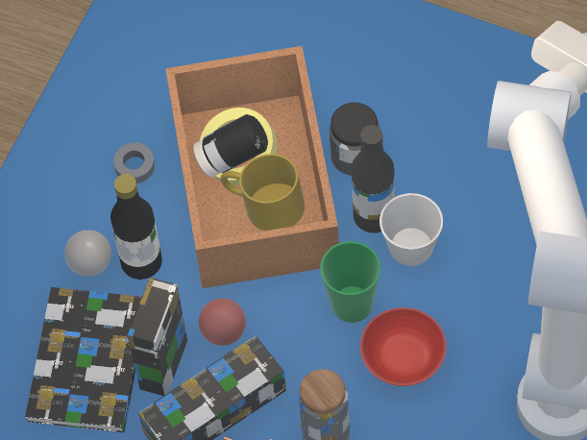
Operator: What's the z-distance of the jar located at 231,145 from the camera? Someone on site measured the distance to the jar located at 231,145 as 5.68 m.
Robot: 5.68 m
